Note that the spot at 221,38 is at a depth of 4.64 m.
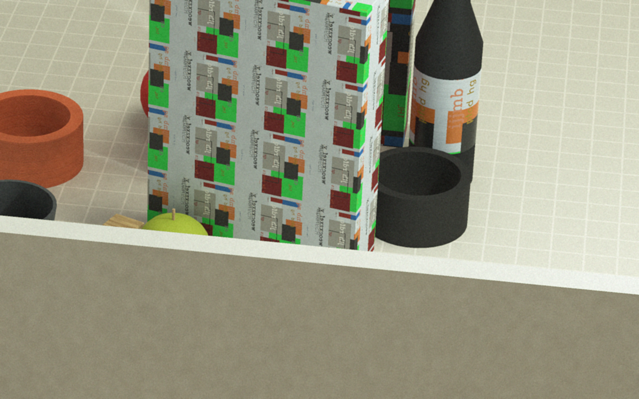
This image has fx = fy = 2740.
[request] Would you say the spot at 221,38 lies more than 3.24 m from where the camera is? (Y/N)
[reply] Y
